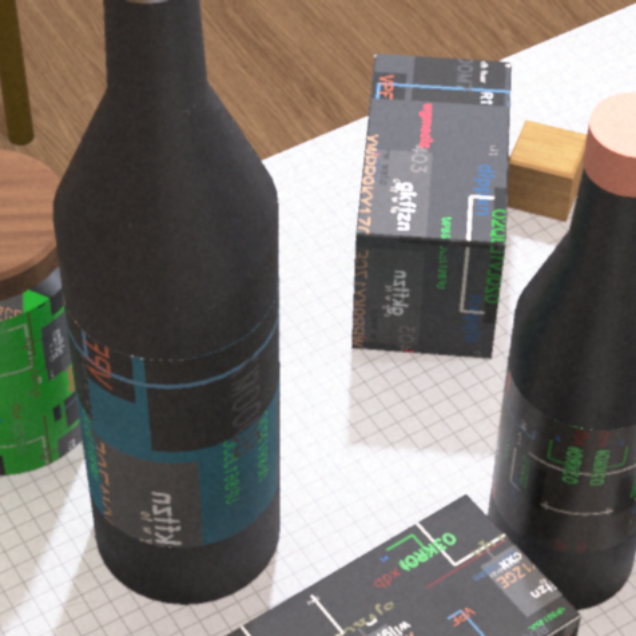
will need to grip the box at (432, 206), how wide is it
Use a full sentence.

The box at (432, 206) measures 61 mm across.

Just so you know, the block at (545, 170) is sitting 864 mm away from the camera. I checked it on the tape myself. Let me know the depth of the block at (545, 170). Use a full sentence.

The block at (545, 170) is at a depth of 864 mm.

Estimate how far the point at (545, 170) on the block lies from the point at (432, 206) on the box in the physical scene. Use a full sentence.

Measured point to point, the point at (432, 206) on the box and the point at (545, 170) on the block are 97 mm apart.

